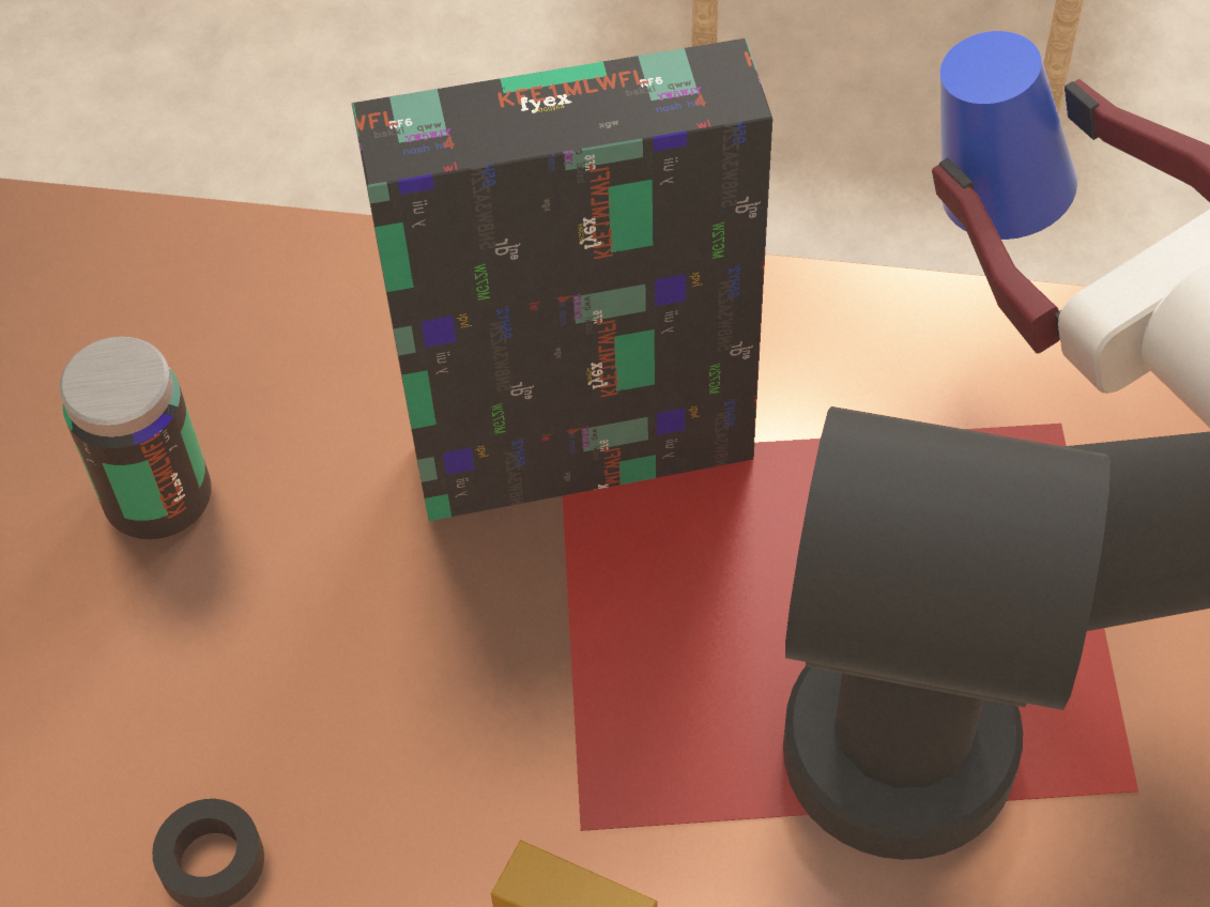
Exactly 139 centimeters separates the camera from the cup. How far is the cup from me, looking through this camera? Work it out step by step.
Depth = 139.0 cm, as given
Answer: 139.0 cm
